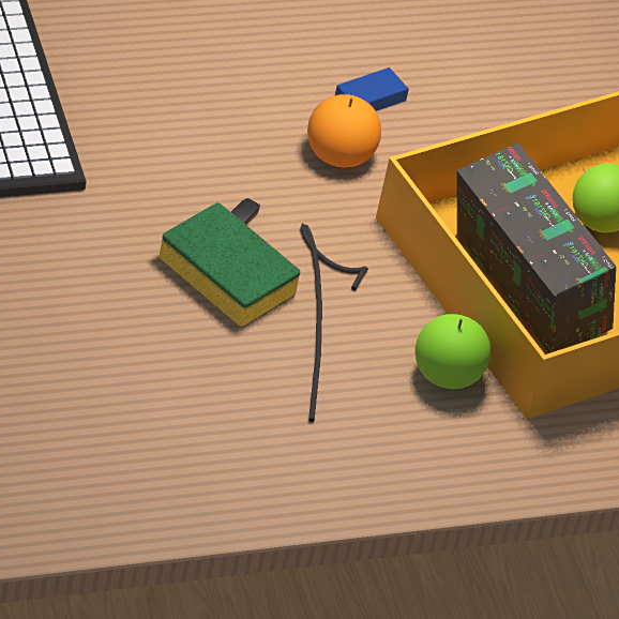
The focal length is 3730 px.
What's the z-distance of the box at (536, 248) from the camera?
approximately 3.2 m
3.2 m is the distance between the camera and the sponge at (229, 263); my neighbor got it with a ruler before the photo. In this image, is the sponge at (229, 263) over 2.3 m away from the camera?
yes
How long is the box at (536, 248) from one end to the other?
approximately 0.2 m
